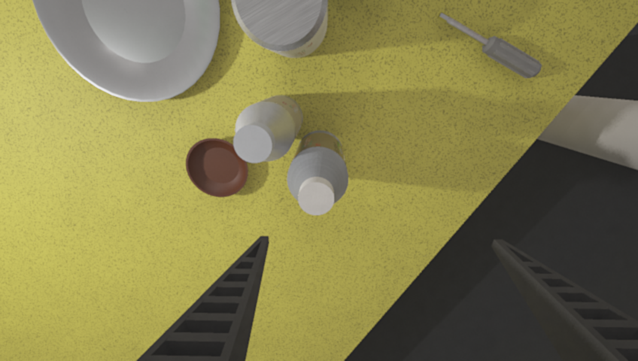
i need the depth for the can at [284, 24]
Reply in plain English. It's roughly 21 centimetres from the lens.
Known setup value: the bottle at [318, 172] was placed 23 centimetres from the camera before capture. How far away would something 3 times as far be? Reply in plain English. Going by the figure you gave, it's 69 centimetres.
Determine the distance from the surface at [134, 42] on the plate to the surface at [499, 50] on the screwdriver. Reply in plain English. I get 38 centimetres.
